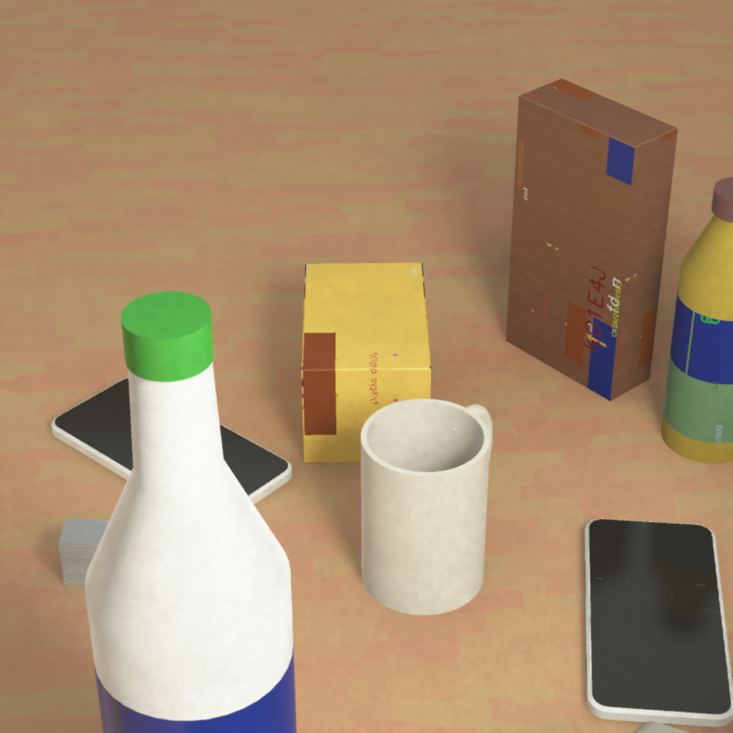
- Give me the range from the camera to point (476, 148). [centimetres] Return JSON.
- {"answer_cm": 131.7}
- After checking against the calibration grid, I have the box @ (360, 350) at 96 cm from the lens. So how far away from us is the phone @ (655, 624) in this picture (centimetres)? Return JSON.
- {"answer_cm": 85.5}
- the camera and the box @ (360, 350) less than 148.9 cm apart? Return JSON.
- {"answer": true}
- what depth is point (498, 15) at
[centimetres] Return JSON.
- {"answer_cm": 154.5}
